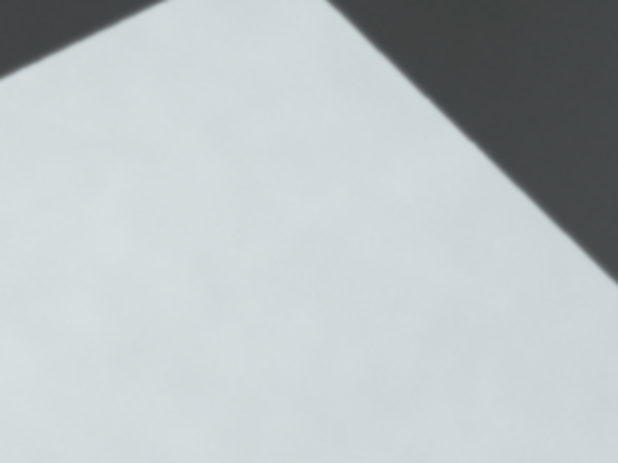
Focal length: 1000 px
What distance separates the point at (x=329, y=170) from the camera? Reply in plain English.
It's about 39 centimetres away.
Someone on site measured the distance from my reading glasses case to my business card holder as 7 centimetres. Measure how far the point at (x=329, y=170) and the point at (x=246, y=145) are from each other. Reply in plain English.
It comes to 3.3 centimetres.
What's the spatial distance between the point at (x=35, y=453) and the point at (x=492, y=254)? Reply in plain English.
Roughly 18.8 centimetres in a straight line.
